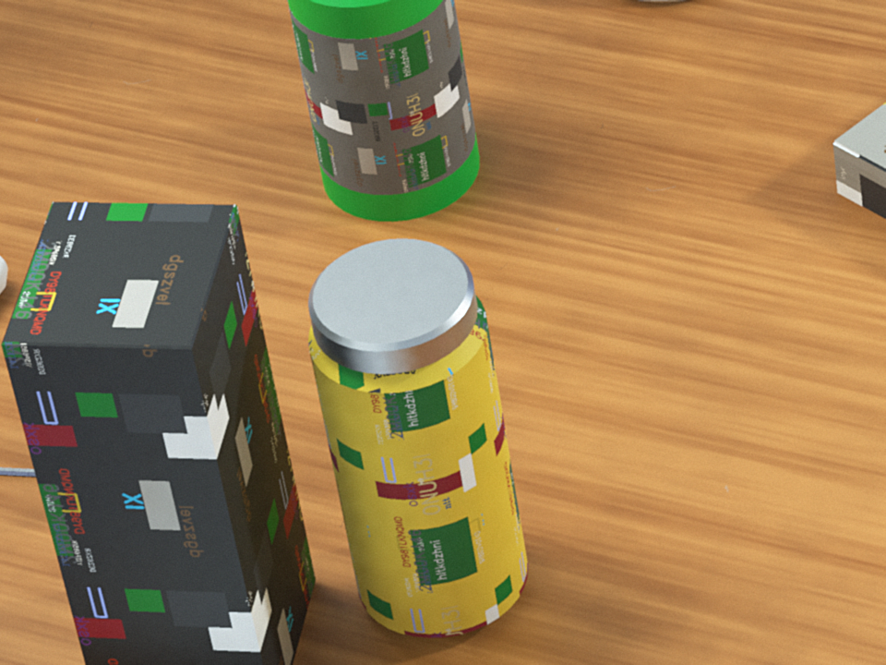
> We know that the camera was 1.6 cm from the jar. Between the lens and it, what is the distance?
I think there's been a mix-up: it looks like 1.64 meters, not 1.6 cm.
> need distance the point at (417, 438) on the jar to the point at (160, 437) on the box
That's roughly 0.1 meters.
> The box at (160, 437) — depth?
Around 1.6 meters.
